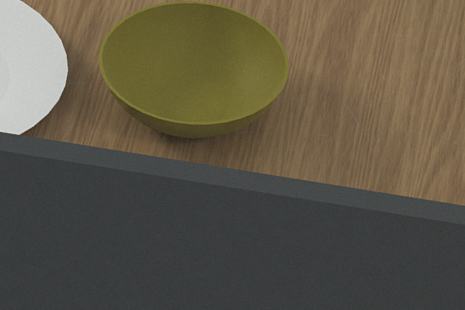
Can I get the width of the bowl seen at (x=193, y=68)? Around 17 centimetres across.
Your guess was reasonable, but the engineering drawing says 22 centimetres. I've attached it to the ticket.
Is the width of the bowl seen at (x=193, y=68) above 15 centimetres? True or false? true
